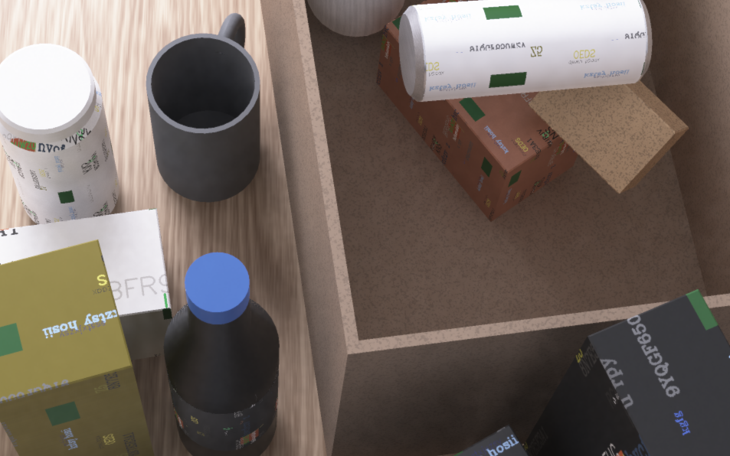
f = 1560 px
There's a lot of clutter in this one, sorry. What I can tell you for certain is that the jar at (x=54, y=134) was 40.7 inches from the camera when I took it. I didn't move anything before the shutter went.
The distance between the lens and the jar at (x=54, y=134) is 40.7 inches.
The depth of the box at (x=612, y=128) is 43 inches.
